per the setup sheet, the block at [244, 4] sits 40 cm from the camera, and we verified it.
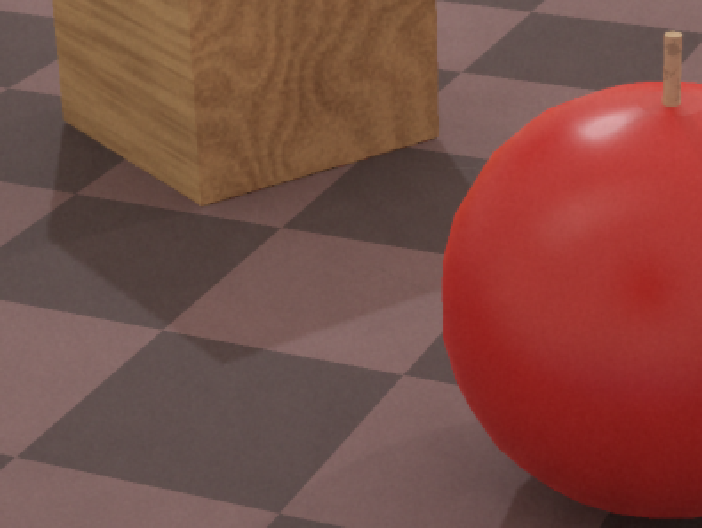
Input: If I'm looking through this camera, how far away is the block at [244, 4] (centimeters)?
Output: 40 cm from the camera.
